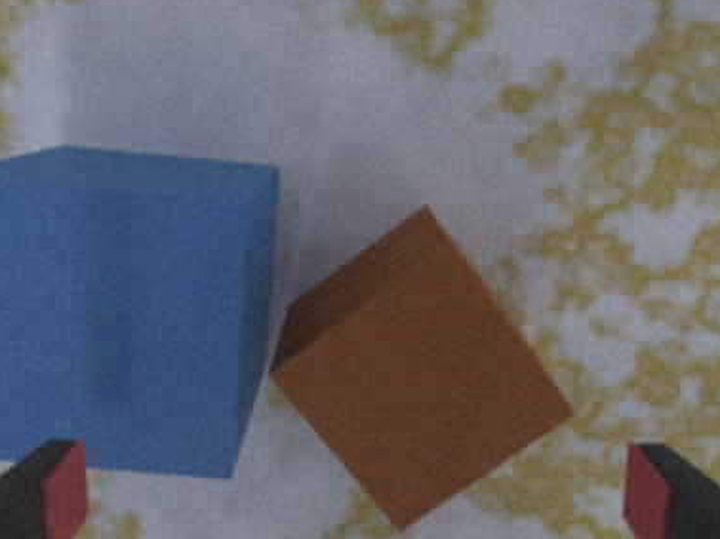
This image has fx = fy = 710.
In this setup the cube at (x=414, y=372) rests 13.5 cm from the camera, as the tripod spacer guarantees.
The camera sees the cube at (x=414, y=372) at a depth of 13.5 cm.
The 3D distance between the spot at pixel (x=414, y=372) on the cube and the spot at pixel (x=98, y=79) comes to 9.7 cm.
